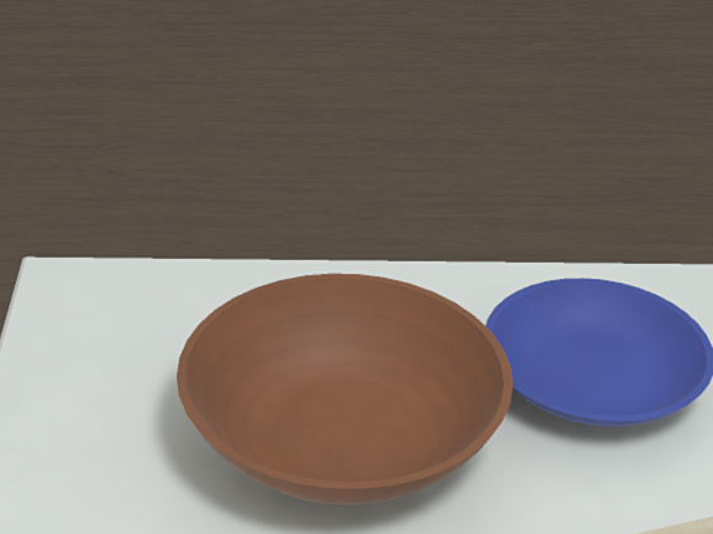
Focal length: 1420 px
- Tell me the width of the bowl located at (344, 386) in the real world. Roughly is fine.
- 11 cm
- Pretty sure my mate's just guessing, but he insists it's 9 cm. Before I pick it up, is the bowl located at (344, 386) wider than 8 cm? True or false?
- true
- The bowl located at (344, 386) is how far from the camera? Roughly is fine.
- 51 cm
